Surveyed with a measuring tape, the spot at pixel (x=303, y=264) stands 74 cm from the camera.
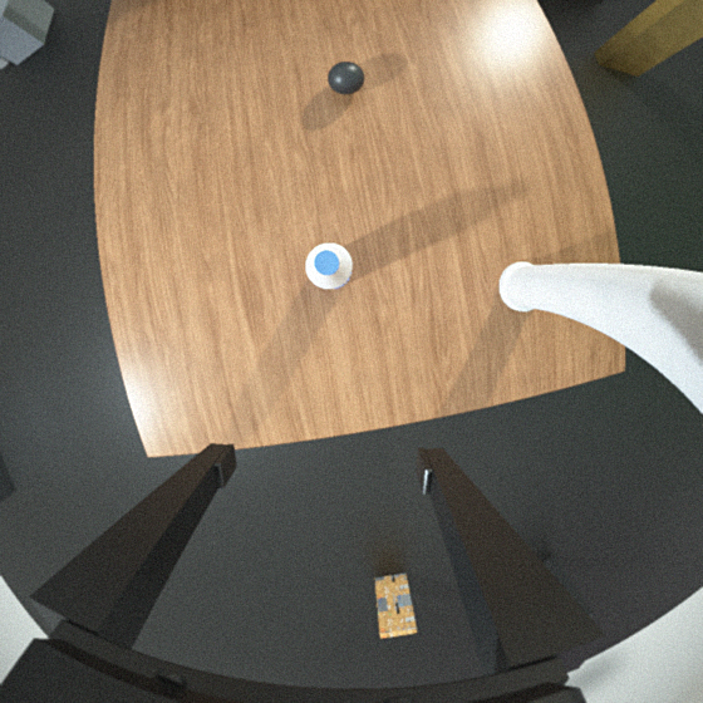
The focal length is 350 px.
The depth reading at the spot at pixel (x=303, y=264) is 74 cm.
